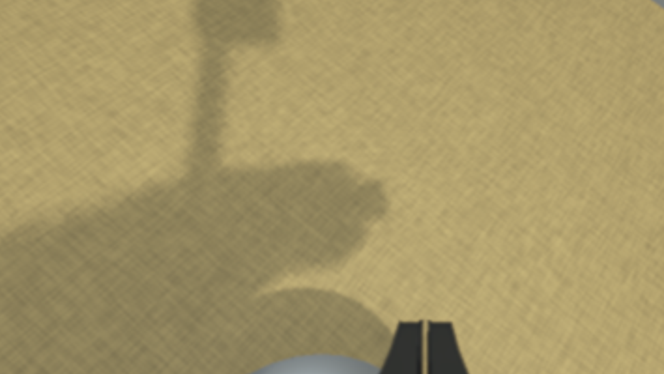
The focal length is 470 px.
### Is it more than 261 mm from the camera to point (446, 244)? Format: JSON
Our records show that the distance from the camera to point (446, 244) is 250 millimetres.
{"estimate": false}

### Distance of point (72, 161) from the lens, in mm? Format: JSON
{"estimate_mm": 261}

